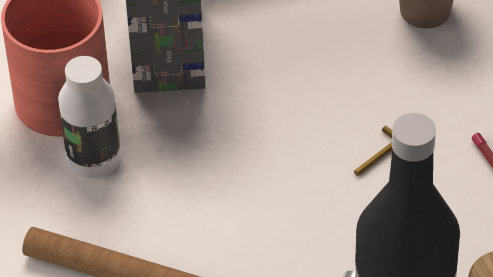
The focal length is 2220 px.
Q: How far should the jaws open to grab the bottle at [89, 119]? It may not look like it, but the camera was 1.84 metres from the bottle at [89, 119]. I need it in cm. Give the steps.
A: Depth ≈ 184.0 cm, as given
Endpoints: (60, 120), (116, 113)
Span in pixels = √((116 - 60)² + (120 - 113)²) = 56 px
Physical span = depth × span in pixels / focal length = 184.0 × 56 / 2220 = 4.6 cm
